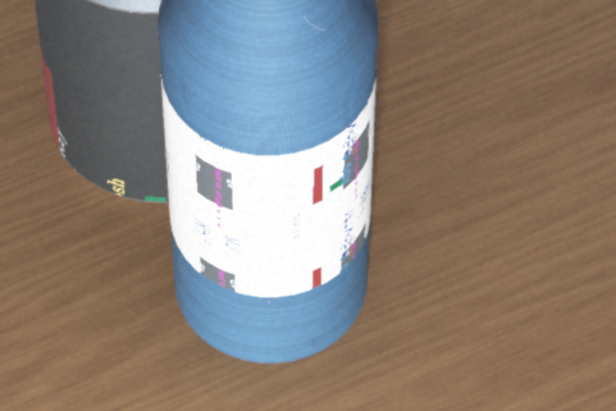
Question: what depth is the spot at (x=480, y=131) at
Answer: 97.3 cm

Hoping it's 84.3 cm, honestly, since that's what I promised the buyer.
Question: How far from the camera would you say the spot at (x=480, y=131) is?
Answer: 97.3 cm

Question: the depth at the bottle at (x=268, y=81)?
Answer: 80.5 cm

